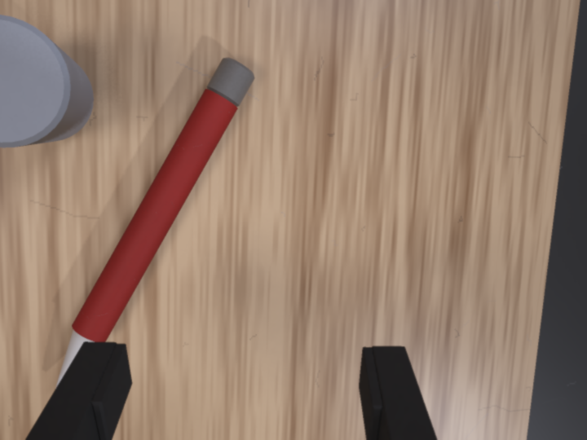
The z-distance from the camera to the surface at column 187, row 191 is 7.3 inches.
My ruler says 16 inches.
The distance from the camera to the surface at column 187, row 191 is 16 inches.
